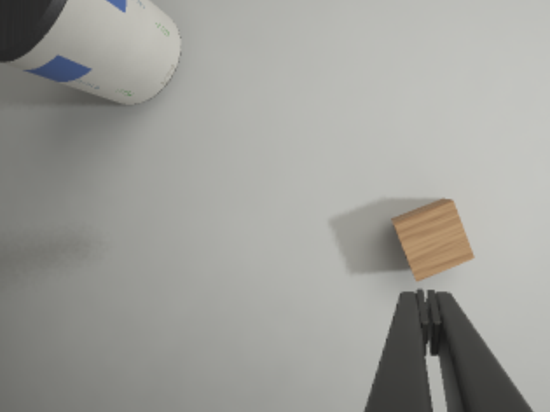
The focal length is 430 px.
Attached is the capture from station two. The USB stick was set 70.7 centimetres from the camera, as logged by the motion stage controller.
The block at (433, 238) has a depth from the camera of 20.3 centimetres.
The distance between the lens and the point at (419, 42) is 23.1 centimetres.
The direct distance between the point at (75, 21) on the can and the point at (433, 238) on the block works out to 19.9 centimetres.
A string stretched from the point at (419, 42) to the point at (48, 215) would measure 28.7 centimetres.
